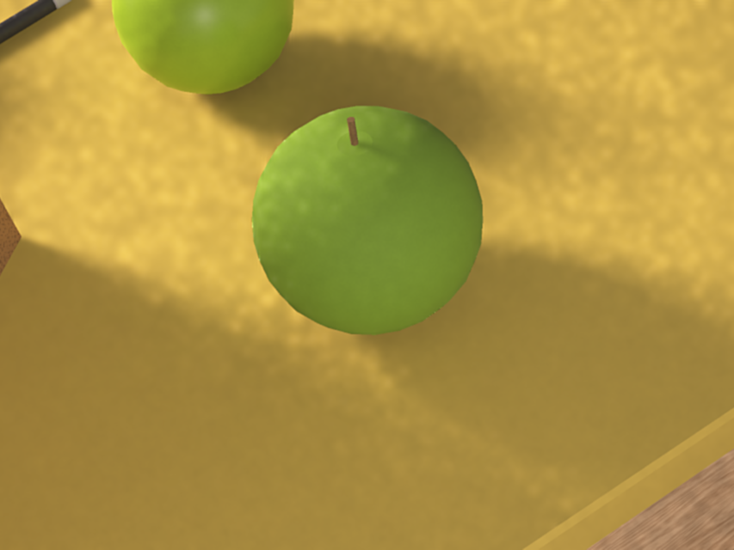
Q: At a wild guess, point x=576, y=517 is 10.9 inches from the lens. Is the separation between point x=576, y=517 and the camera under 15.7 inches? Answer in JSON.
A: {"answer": true}
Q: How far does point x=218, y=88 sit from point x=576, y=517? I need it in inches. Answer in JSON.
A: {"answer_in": 9.3}
